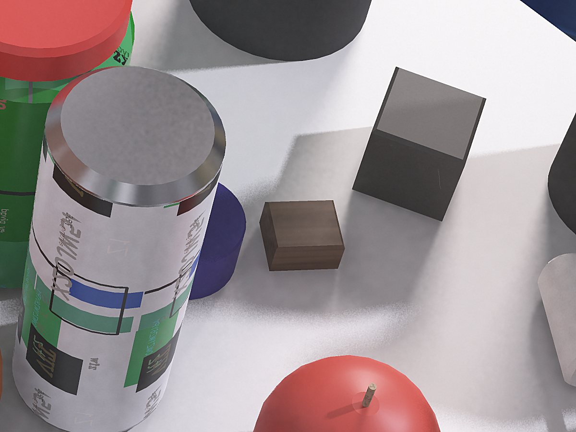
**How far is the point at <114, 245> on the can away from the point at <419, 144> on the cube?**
180 millimetres

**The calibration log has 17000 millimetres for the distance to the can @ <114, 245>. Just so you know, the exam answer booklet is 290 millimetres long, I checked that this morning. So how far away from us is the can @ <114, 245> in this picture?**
It looks closer to 564 millimetres, so I'd double-check that 17000 millimetres.

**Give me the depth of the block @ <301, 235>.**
702 millimetres

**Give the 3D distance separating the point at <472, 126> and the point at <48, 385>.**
194 millimetres

